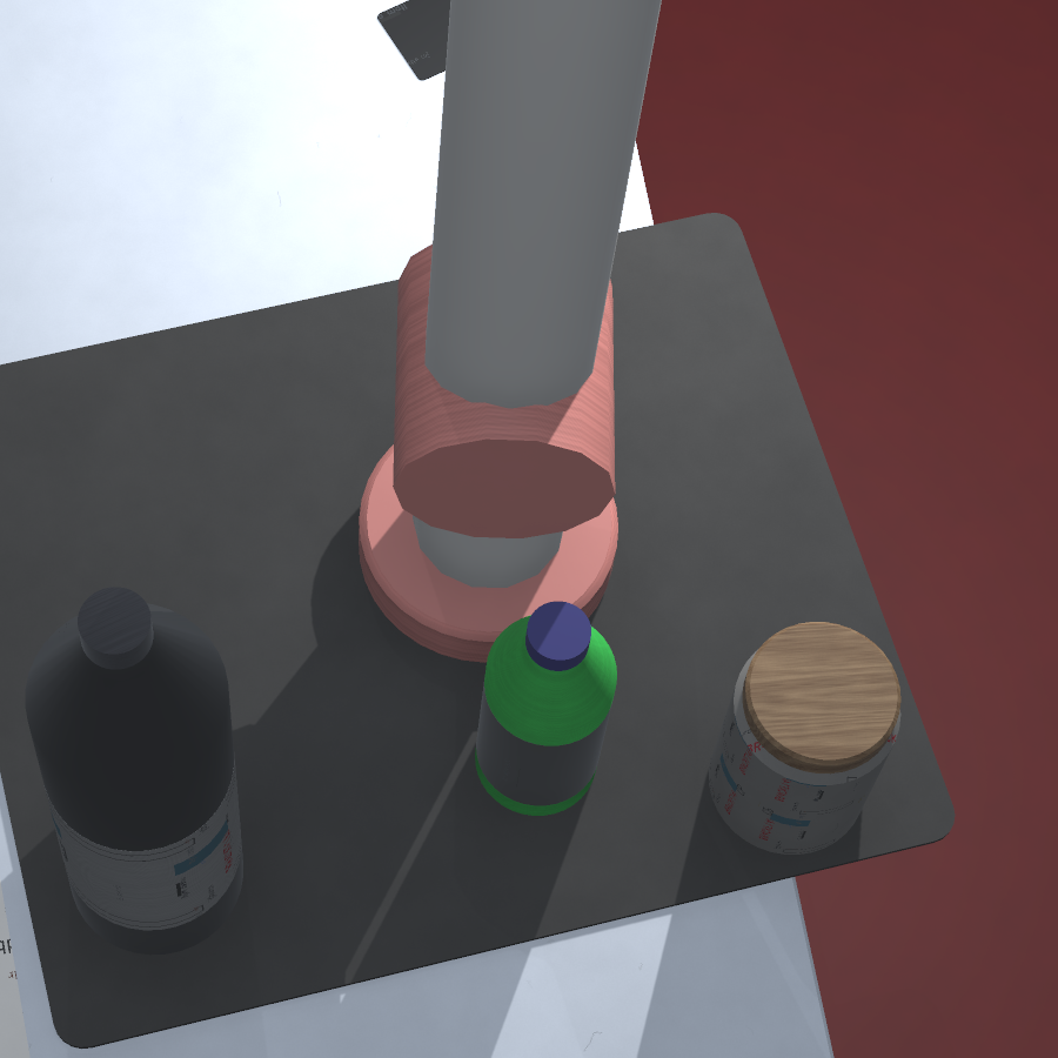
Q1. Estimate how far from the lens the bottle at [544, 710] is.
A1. 1.32 m

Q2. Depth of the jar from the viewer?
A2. 1.32 m

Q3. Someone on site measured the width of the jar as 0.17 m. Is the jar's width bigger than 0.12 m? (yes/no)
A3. yes

